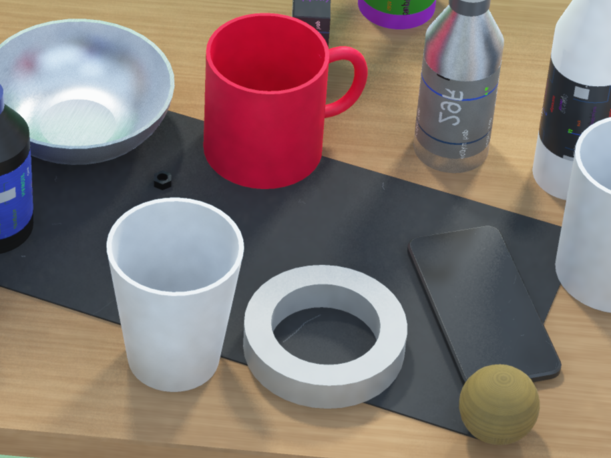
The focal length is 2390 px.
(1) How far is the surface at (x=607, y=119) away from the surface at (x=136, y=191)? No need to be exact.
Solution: 35 cm
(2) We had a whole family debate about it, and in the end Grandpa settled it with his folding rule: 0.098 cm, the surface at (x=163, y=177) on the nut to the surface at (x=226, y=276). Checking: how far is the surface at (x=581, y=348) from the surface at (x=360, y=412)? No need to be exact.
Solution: 17 cm
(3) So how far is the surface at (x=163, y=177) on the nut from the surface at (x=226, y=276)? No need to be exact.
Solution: Roughly 23 cm. The 0.098 cm figure must have the wrong number or unit.
